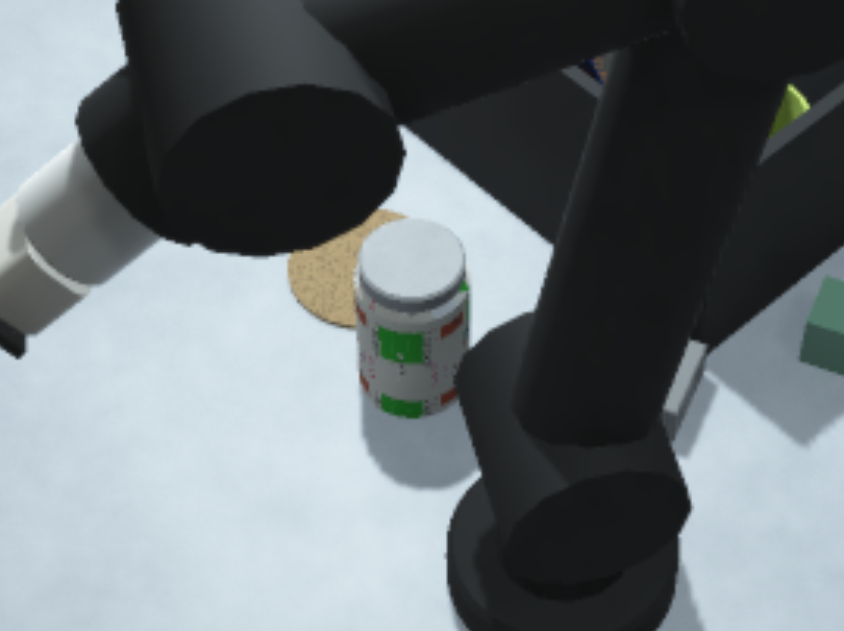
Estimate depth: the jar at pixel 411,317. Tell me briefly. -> About 134 centimetres from the camera.
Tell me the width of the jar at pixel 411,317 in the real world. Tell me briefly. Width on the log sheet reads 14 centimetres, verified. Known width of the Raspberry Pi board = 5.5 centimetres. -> From what you told me, 14 centimetres.
